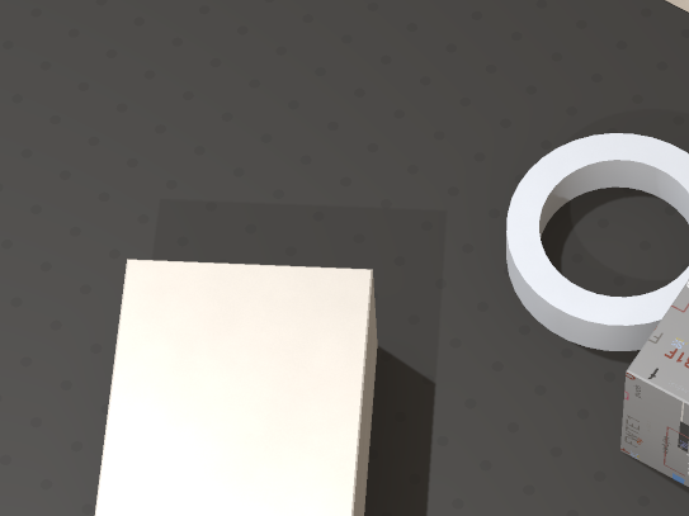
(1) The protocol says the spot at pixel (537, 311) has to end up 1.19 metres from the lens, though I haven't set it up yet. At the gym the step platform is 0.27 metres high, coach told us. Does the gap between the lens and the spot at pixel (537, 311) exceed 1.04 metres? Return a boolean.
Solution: True
